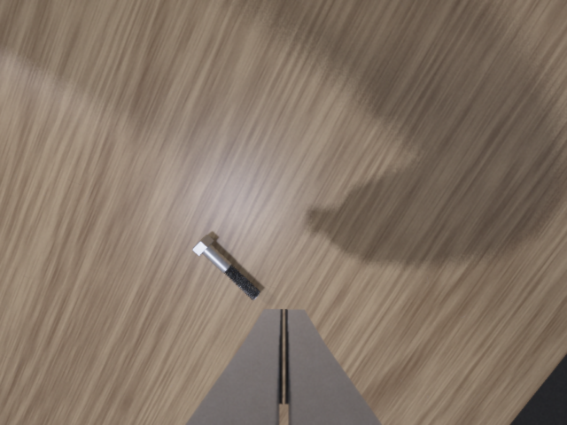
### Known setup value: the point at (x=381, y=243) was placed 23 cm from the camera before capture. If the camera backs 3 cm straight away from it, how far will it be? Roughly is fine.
26 cm.

